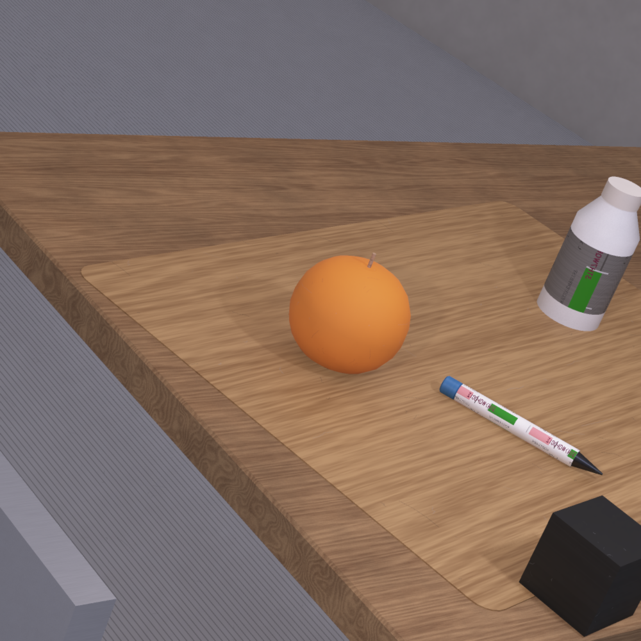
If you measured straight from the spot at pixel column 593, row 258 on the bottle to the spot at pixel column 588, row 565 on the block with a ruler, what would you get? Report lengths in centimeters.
39.4 cm.
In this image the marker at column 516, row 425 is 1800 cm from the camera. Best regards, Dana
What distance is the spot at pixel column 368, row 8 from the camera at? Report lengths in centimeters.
430.9 cm.
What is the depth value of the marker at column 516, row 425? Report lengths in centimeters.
I think there's been a mix-up: it looks like 123.3 cm, not 1800 cm.
